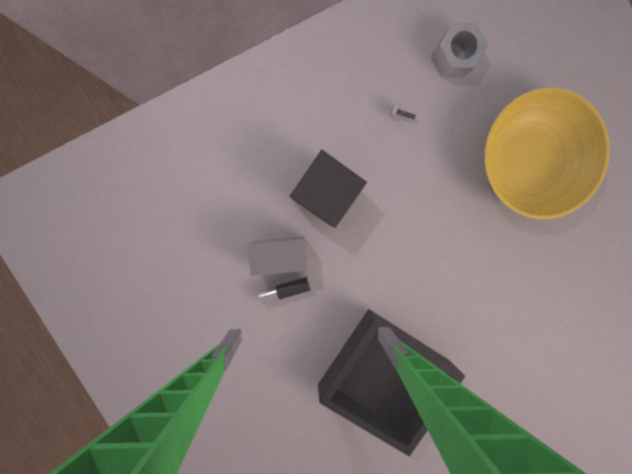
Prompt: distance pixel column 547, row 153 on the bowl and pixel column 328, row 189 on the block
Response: 0.23 m

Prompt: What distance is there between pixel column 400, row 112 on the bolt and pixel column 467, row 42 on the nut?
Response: 0.089 m

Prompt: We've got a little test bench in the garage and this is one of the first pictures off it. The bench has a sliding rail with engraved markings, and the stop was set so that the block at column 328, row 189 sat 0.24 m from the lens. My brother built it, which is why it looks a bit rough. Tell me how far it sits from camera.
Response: 0.24 m

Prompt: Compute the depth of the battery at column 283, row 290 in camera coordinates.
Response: 0.279 m

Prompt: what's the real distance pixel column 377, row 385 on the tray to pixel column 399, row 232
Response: 0.161 m

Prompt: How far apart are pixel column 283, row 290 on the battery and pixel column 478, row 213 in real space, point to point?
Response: 0.211 m

